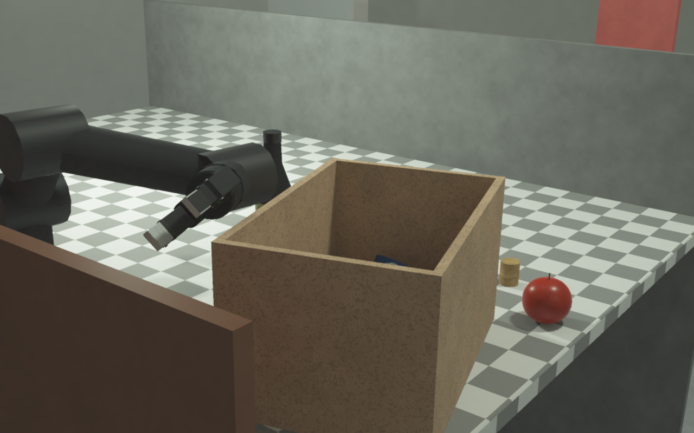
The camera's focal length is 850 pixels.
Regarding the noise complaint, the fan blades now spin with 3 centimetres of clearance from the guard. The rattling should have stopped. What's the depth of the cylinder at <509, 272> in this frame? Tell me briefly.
136.9 centimetres.

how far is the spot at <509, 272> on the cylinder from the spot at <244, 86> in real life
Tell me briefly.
About 124.8 centimetres.

